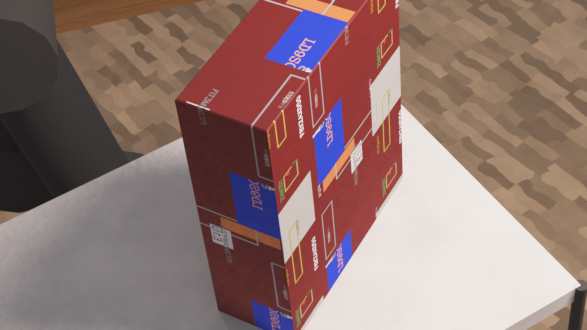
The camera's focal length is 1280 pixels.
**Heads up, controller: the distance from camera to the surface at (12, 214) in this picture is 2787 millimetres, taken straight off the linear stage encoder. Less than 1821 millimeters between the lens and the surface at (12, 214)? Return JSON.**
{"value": false}

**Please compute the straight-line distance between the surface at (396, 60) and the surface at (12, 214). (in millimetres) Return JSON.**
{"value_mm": 1910}

